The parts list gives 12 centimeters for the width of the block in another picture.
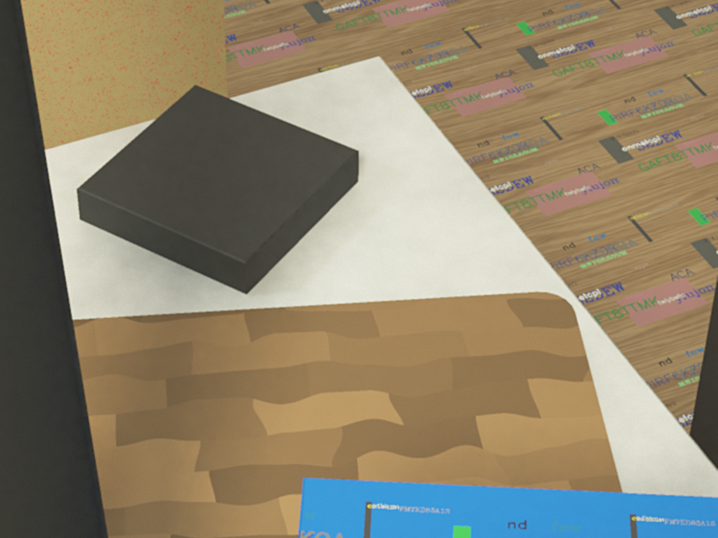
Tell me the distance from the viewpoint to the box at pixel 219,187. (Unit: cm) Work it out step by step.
Physical size ≈ 10.4 cm
Endpoints: (127, 144), (313, 227)
Size in pixels = √((313 - 127)² + (227 - 144)²) = 204 px
Focal length ≈ 2050 px
Depth = focal length × physical size / size in pixels = 2050 × 10.4 / 204 = 104.5 cm
